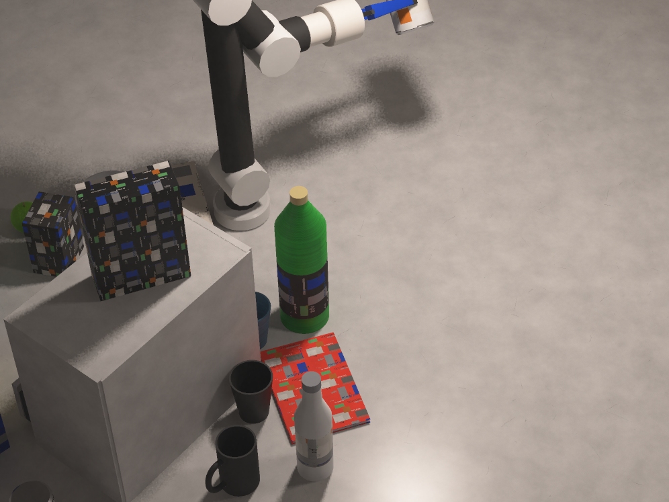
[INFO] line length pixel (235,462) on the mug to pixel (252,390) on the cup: 0.21 meters.
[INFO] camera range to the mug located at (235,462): 2.38 meters.
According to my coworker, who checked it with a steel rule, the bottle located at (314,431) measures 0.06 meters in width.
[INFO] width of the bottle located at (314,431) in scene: 0.06 meters.
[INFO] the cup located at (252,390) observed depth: 2.66 meters.
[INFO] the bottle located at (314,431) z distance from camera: 2.46 meters.
